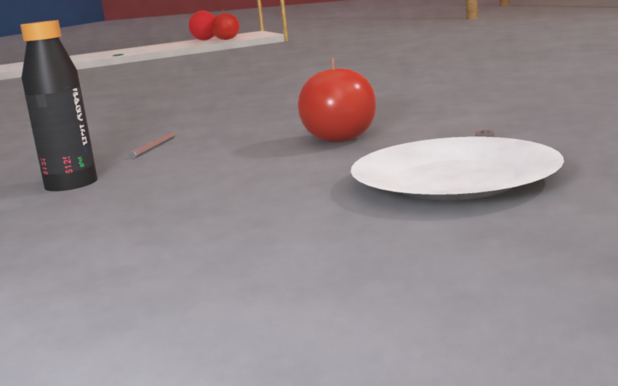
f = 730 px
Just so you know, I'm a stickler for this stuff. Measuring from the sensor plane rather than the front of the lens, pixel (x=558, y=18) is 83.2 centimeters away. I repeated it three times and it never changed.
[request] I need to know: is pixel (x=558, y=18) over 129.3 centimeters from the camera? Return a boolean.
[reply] False
